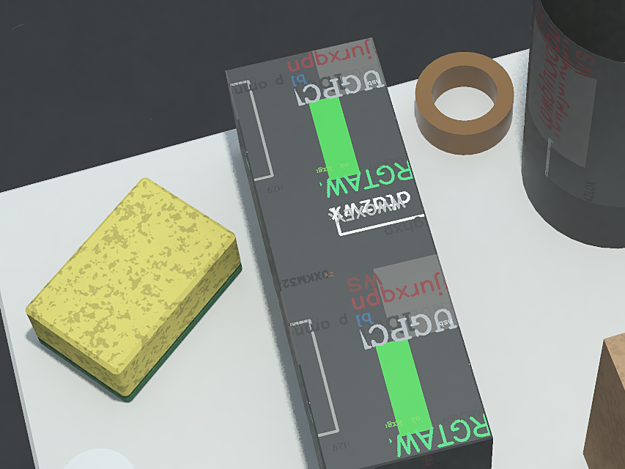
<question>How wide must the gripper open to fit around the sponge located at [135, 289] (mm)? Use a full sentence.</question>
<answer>Measured across, the sponge located at [135, 289] comes to 64 mm.</answer>
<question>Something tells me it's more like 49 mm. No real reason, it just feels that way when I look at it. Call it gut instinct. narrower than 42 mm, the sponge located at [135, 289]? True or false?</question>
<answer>False.</answer>
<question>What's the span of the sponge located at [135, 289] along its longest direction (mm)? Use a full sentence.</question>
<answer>Along its longest axis, the sponge located at [135, 289] measures 92 mm.</answer>
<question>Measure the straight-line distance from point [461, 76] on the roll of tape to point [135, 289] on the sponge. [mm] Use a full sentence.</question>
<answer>The Euclidean distance from point [461, 76] on the roll of tape to point [135, 289] on the sponge measures 200 mm.</answer>
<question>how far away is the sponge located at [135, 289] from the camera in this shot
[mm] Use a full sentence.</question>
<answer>The camera sees the sponge located at [135, 289] at a depth of 806 mm.</answer>
